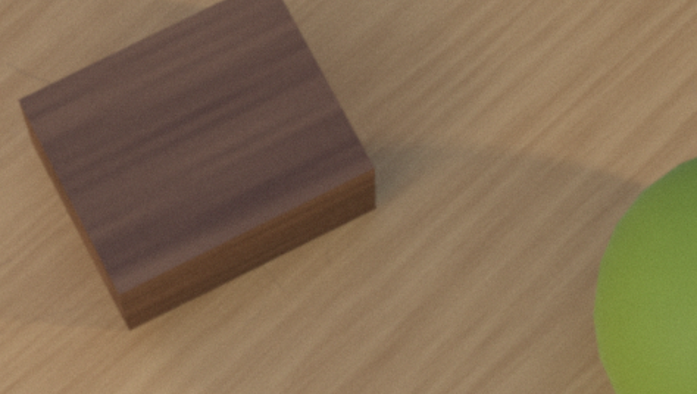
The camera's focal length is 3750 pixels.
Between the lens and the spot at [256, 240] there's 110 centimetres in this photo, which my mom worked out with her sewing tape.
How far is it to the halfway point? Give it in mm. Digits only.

550

